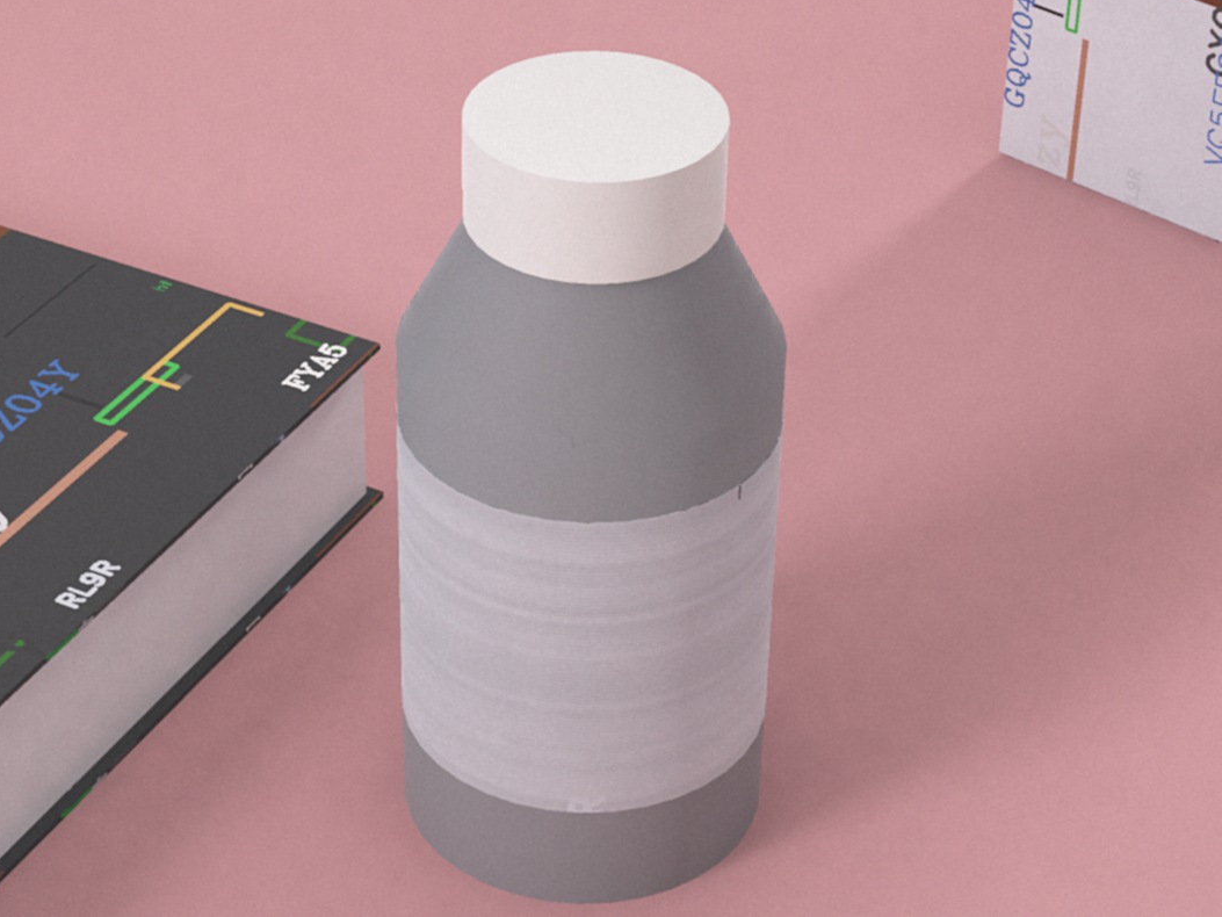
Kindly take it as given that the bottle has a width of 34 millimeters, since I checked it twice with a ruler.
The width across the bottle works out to 34 millimeters.
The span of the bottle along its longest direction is 80 millimeters.
